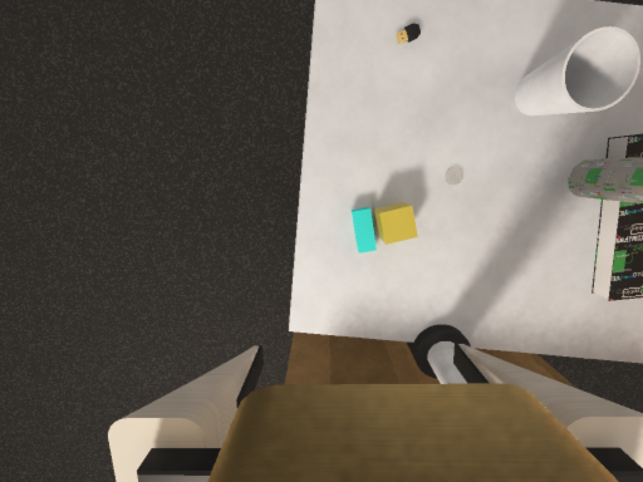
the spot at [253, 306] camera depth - 138 centimeters
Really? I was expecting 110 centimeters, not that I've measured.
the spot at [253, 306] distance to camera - 138 centimeters
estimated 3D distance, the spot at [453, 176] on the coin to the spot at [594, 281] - 28.6 centimeters
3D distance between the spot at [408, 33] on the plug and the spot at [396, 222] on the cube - 24.1 centimeters
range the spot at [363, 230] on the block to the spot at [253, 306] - 108.3 centimeters
